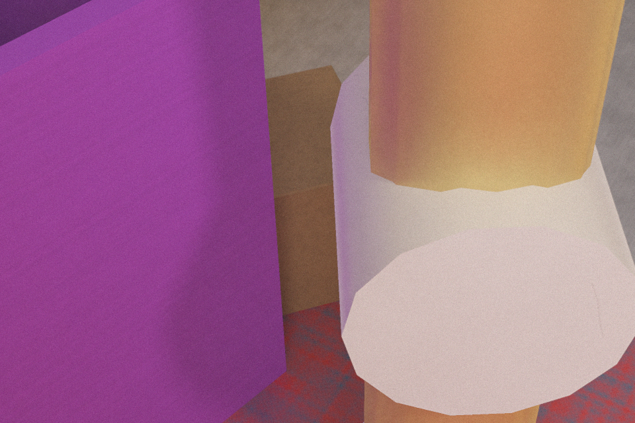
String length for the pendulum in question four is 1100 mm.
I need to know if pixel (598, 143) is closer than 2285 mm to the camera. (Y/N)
Y.
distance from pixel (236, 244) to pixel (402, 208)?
164 mm.
